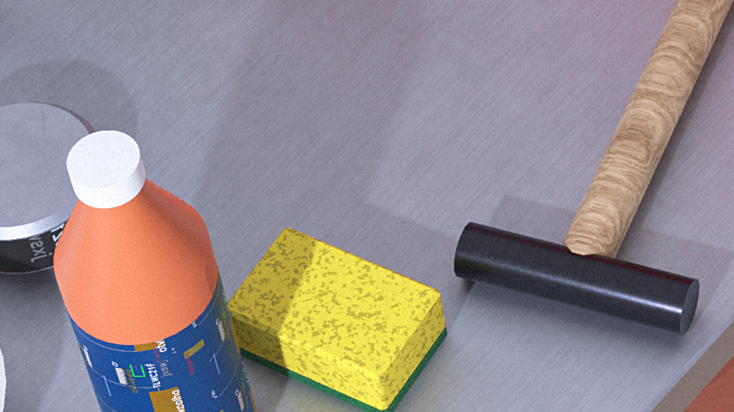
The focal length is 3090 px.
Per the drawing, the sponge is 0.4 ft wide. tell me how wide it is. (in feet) 0.4 ft
